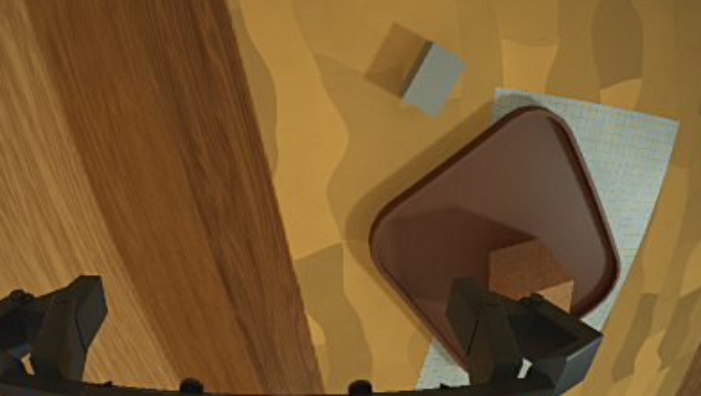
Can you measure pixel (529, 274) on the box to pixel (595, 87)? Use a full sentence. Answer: Measured in 3D, the distance from pixel (529, 274) on the box to pixel (595, 87) is 18.9 cm.
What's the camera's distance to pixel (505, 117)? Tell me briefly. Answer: Pixel (505, 117) sits 38.7 cm from the camera.
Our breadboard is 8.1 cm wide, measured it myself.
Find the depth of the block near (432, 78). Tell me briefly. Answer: The camera depth at the block near (432, 78) is 34.9 cm.
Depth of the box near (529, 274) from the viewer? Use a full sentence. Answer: The distance between the lens and the box near (529, 274) is 40.6 cm.
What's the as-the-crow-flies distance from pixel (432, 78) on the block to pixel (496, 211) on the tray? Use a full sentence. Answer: Measured in 3D, the distance from pixel (432, 78) on the block to pixel (496, 211) on the tray is 15.4 cm.
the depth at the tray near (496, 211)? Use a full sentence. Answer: In camera coordinates, the tray near (496, 211) has a depth of 43 cm.
